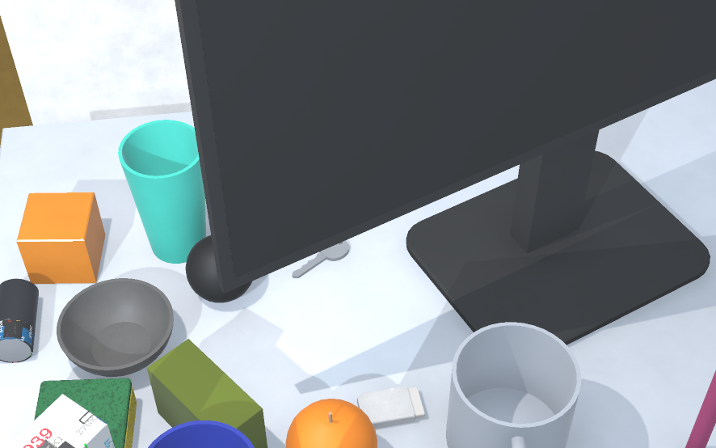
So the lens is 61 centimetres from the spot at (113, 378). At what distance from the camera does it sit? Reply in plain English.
The depth at the spot at (113, 378) is 61 centimetres.
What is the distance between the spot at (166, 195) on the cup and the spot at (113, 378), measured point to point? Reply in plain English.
The straight-line distance between the spot at (166, 195) on the cup and the spot at (113, 378) is 10.9 centimetres.
